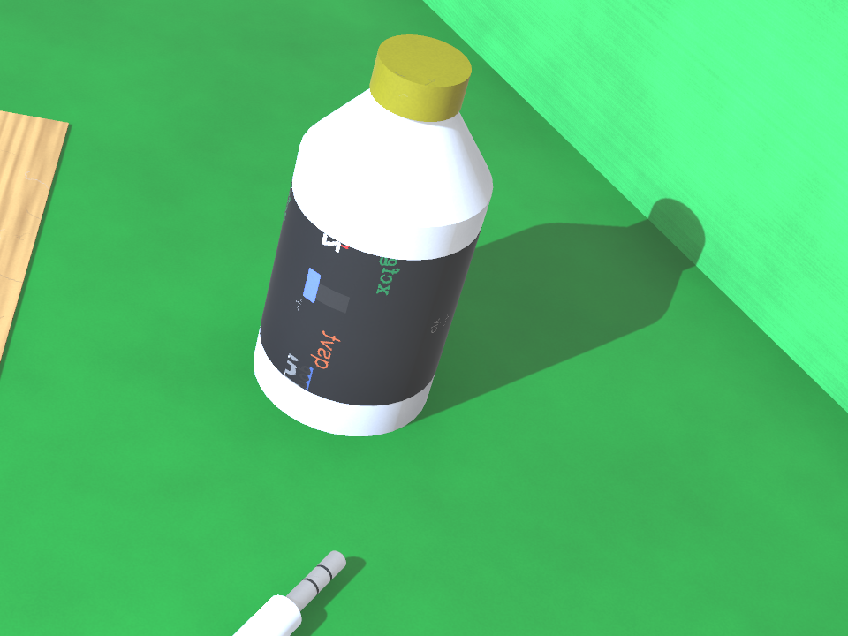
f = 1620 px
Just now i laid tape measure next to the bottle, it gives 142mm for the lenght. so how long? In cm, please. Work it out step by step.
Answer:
Physical span ~ 14.2 cm (as stated)
There's nothing to calculate: the length is 14.2 cm.
